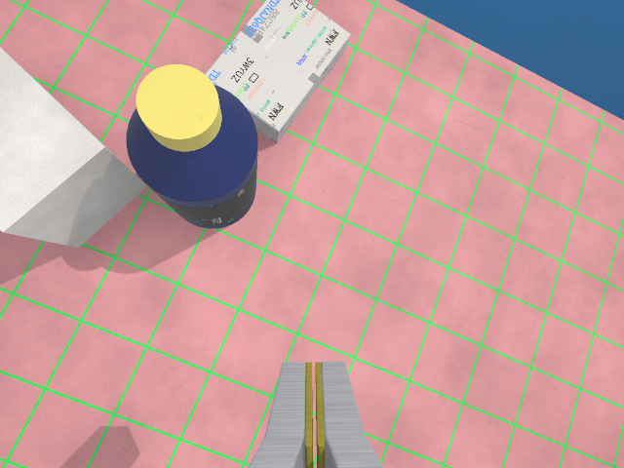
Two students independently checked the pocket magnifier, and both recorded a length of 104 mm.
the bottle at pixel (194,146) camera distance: 146 mm
